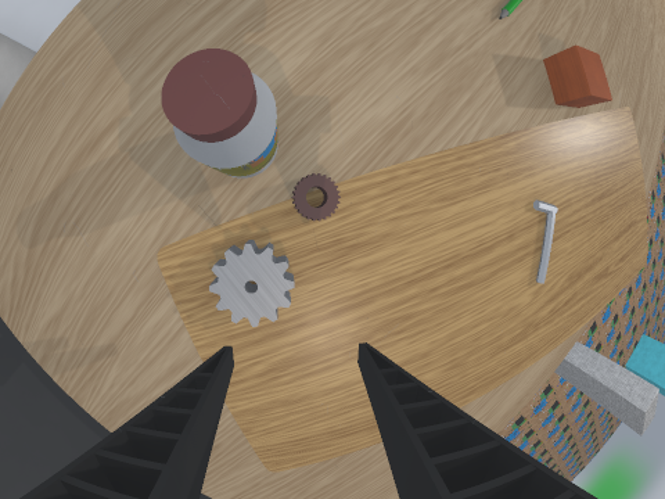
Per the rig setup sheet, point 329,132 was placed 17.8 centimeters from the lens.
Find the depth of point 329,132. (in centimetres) 17.8 centimeters.
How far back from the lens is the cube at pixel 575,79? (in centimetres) 17.1 centimeters.
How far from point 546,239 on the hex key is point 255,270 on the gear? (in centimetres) 23.4 centimeters.
